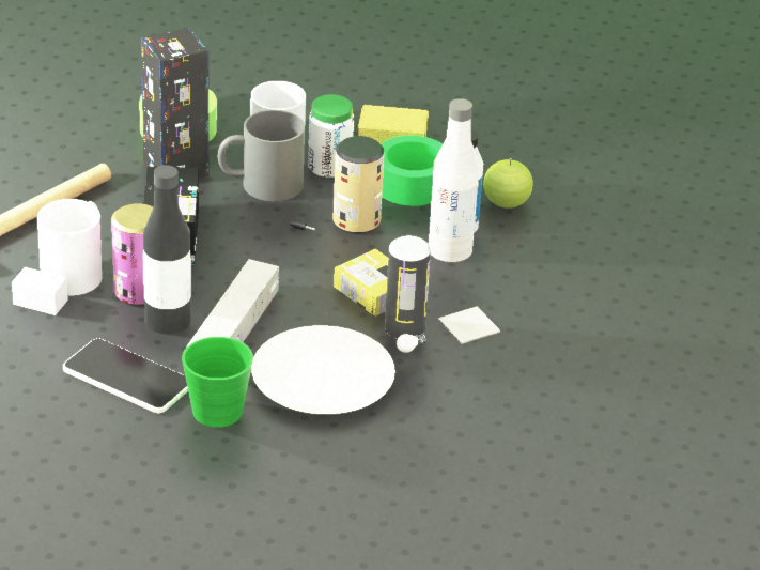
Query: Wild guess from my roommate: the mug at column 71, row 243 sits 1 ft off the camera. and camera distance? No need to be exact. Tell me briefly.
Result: 10 ft.
